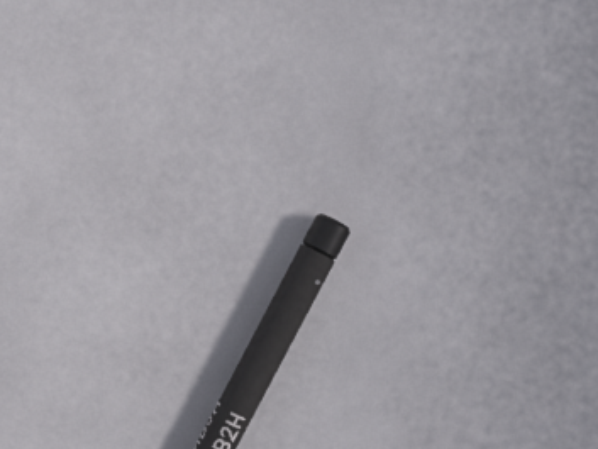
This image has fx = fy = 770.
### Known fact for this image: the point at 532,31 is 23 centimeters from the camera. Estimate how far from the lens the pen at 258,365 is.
20.8 centimeters

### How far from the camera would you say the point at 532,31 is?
23 centimeters

